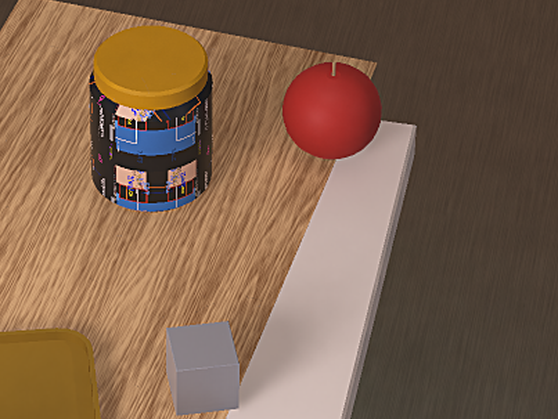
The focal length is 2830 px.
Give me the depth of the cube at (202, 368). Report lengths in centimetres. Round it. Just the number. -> 171
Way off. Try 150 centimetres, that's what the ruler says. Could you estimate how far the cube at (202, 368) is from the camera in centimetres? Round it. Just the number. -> 150
